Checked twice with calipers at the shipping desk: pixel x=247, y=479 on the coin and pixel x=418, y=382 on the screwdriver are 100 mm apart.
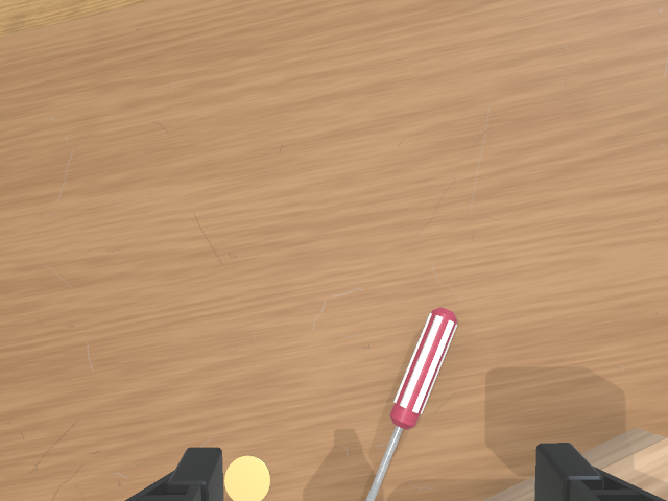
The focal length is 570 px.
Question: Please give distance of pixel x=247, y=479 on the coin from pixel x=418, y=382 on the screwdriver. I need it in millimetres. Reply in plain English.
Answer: 100 mm

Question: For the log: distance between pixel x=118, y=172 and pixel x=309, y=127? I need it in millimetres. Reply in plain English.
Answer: It comes to 115 mm.

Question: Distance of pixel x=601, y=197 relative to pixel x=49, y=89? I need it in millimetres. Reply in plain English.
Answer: It comes to 325 mm.

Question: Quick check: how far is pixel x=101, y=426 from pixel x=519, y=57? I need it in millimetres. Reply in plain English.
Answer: It comes to 303 mm.

